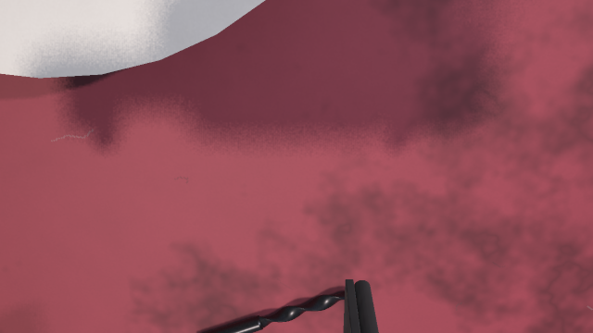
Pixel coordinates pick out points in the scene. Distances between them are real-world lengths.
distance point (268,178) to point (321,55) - 44mm.
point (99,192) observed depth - 184mm.
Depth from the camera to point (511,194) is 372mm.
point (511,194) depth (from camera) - 372mm.
